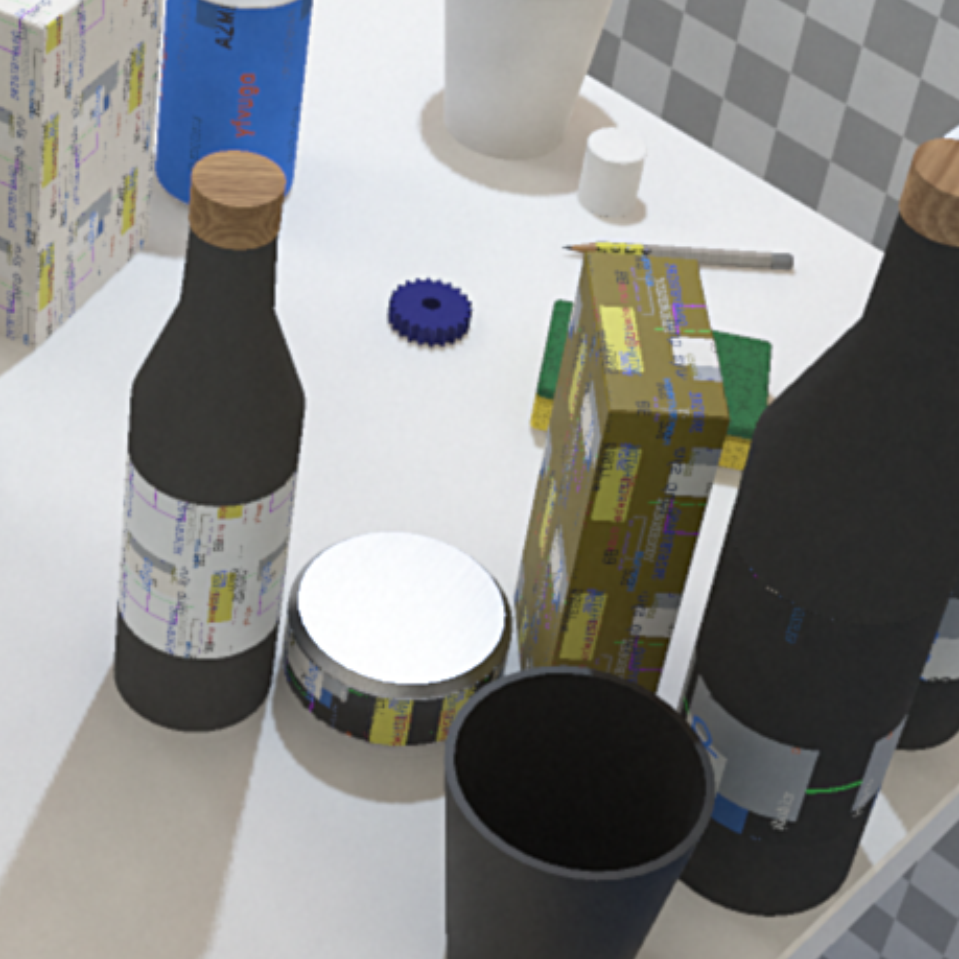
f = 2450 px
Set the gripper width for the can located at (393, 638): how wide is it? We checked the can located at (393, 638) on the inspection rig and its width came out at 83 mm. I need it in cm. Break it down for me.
Physical size = 8.3 cm, as given
No estimate is needed, so the answer is 8.3 cm.
